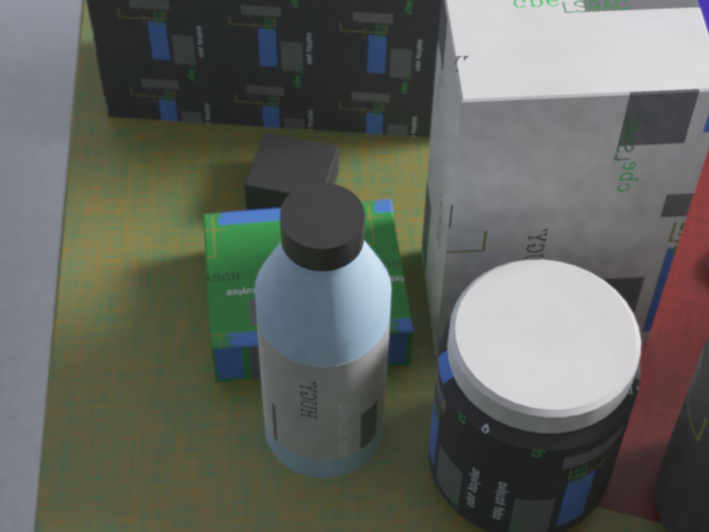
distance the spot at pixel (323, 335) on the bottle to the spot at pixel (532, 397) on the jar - 3 inches
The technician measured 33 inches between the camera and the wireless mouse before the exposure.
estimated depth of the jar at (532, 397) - 20 inches
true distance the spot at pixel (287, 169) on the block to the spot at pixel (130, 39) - 4 inches
